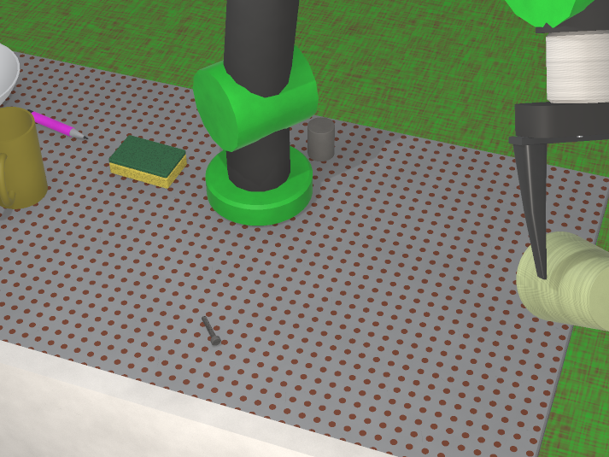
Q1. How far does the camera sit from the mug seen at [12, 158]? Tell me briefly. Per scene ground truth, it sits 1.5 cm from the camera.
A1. It looks closer to 1.5 metres, so I'd double-check that 1.5 cm.

